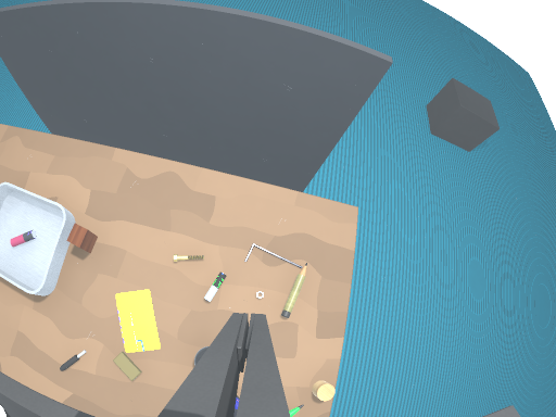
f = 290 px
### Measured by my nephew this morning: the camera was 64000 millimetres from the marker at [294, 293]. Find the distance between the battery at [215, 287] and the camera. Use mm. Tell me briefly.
The depth is 373 millimetres.

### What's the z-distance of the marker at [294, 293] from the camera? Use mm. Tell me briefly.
About 390 millimetres, going by the photo. Is 64000 millimetres a typo?

